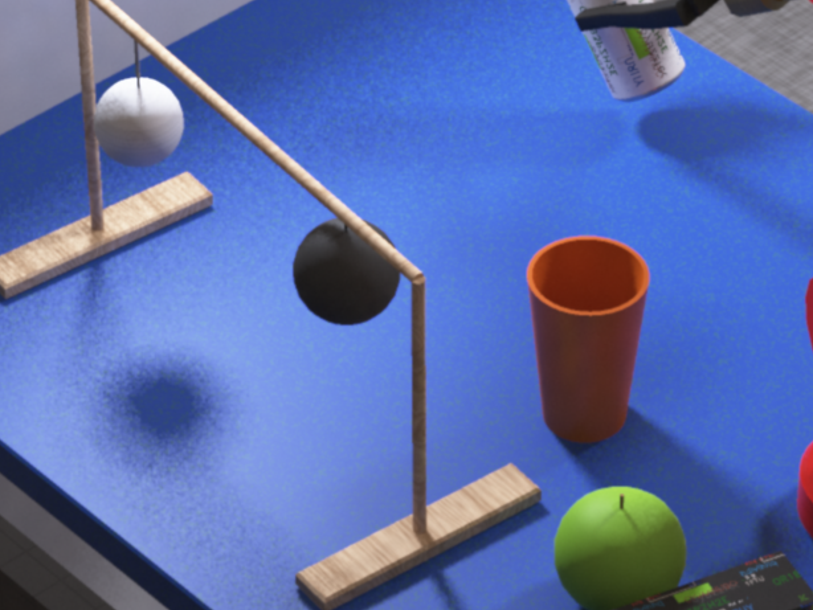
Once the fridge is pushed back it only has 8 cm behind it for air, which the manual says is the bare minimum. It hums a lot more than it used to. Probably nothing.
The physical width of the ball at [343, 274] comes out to 6 cm.
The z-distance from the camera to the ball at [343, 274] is 233 cm.
